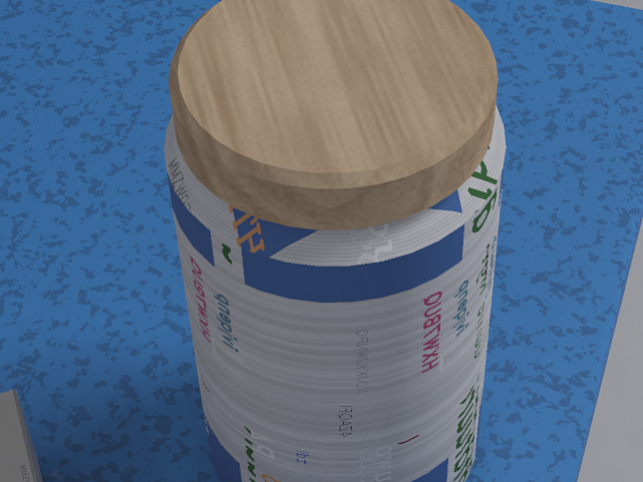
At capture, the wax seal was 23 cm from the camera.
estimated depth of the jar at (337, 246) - 27 cm
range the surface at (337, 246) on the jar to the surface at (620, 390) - 89 cm
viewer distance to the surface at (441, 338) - 30 cm
